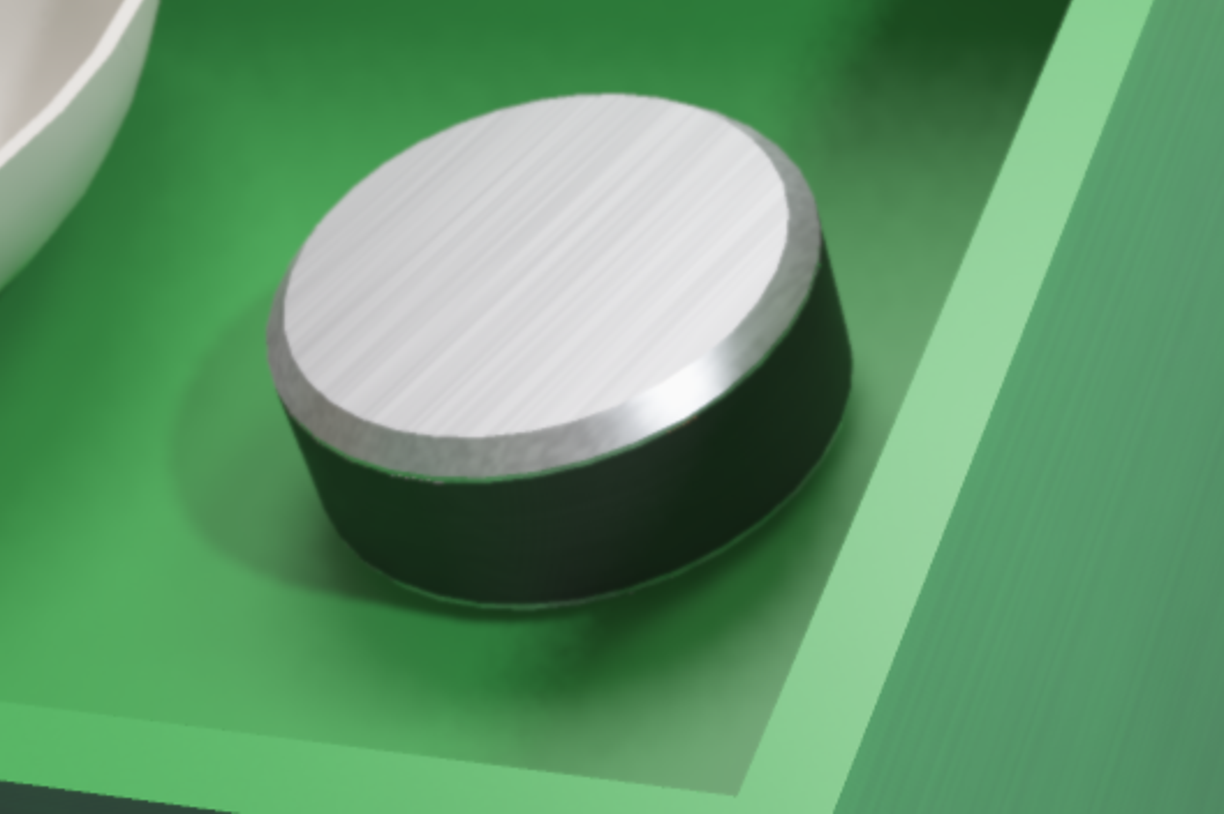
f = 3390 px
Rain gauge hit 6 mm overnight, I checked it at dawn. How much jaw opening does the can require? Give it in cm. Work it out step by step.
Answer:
Distance ≈ 49.5 cm
Endpoints: (290, 420), (833, 284)
Span in pixels = √((833 - 290)² + (420 - 284)²) = 560 px
Physical span = distance · span in pixels / focal length = 49.5 · 560 / 3390 = 8.2 cm
